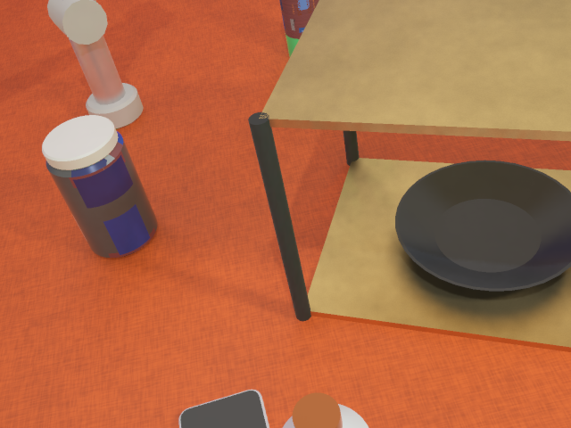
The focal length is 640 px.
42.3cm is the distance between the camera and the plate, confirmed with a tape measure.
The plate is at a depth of 42.3cm.
